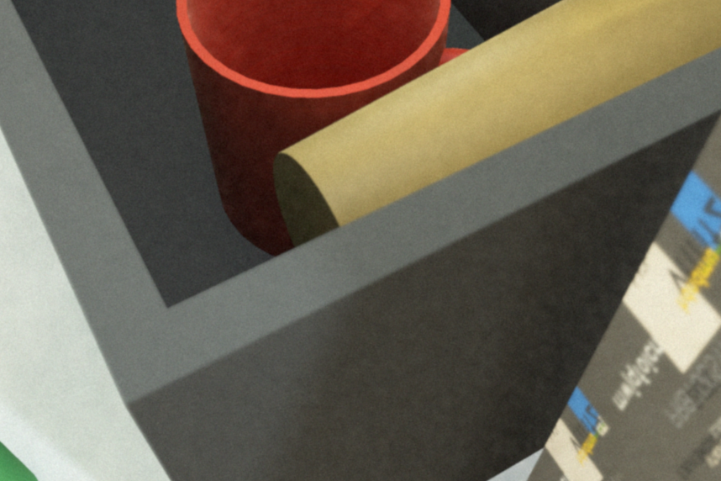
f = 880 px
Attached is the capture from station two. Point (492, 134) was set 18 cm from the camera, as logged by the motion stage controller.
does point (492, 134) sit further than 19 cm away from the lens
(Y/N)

N

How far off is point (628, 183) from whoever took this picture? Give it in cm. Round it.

13

